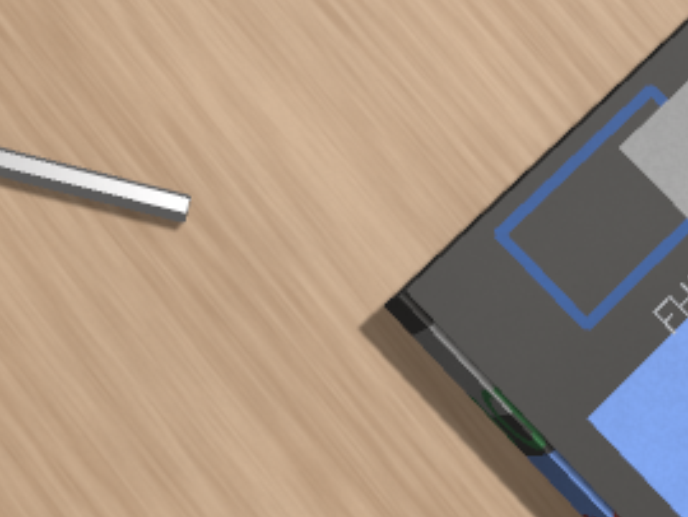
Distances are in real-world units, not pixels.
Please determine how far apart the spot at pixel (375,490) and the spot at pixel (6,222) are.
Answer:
69 mm
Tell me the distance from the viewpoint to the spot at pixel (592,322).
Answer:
180 mm
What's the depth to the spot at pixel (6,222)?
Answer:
173 mm
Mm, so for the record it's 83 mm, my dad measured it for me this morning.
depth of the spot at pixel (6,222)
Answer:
83 mm
